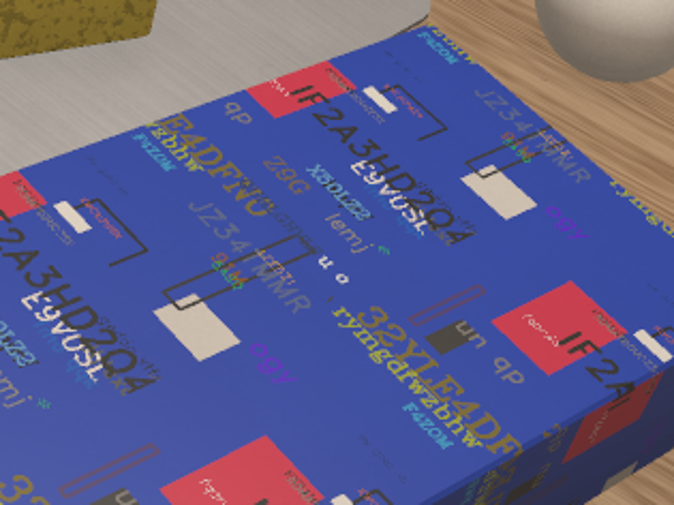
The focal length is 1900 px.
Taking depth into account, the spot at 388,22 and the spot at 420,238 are 12 centimeters apart.
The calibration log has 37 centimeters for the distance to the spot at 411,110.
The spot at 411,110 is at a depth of 37 centimeters.
